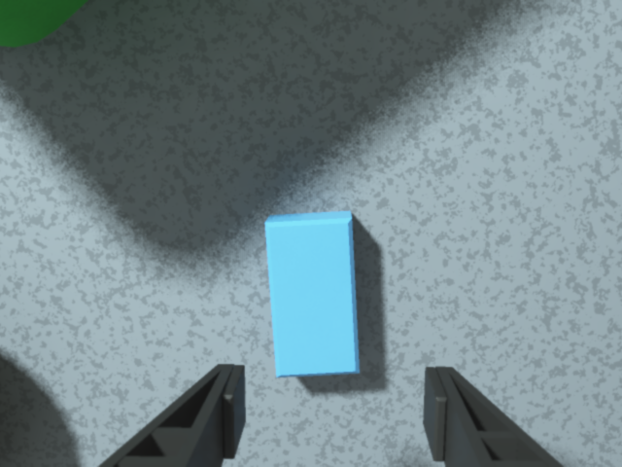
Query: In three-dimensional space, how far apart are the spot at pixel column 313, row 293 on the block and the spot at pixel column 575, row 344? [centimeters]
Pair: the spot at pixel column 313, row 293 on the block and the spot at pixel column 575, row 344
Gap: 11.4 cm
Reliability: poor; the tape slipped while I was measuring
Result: approx. 8.8 cm
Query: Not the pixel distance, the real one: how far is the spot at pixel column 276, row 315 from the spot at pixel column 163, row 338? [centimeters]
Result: approx. 4.3 cm
